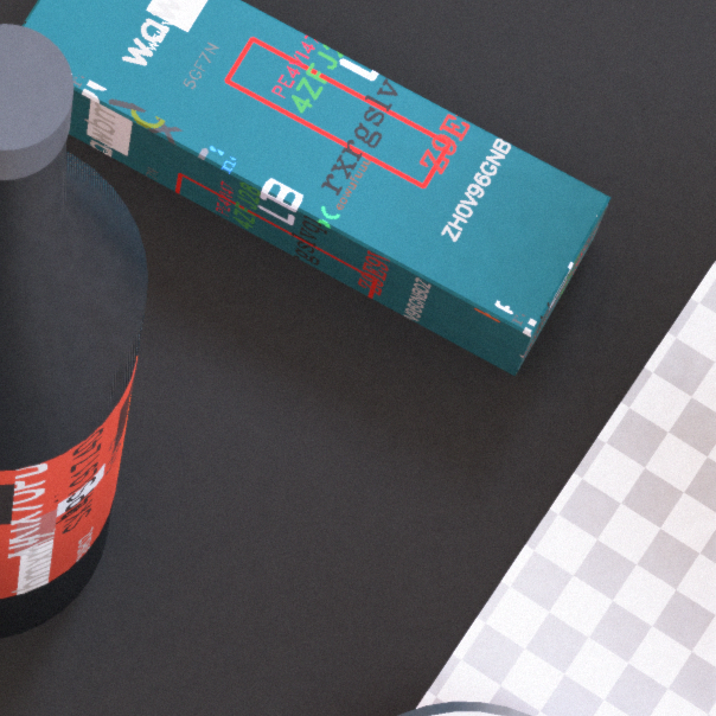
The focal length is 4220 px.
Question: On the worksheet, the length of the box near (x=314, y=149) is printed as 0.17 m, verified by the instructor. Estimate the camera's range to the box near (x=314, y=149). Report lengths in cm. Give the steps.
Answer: Real span ≈ 17.0 cm, as given
Edges: (37, 1), (564, 287)
Span in pixels = √((564 - 37)² + (287 - 1)²) = 600 px
Distance = focal length · real span / span in pixels = 4220 · 17.0 / 600 = 119.6 cm
